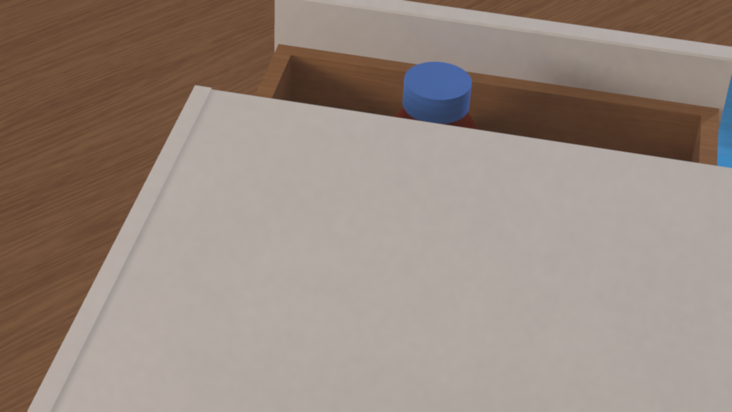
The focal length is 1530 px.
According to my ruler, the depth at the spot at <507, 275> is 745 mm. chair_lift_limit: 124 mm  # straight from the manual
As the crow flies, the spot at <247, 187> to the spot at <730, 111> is 876 mm.
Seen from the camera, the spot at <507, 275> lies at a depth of 745 mm.
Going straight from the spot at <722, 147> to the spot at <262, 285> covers 909 mm.
